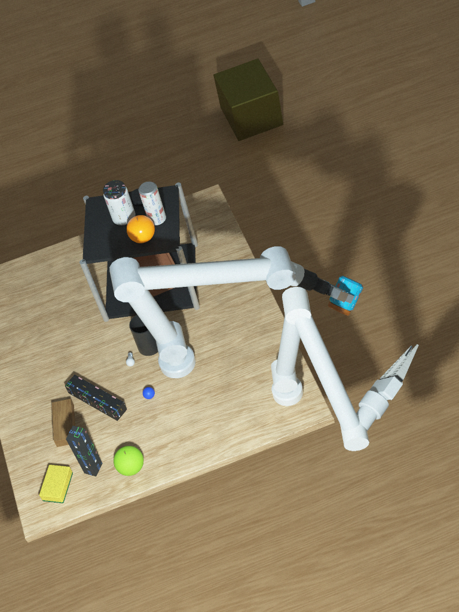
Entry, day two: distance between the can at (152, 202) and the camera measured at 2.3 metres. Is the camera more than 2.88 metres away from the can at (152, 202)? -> no
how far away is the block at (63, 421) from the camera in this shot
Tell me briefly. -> 2.31 metres.
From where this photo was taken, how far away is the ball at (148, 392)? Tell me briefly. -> 2.32 metres.
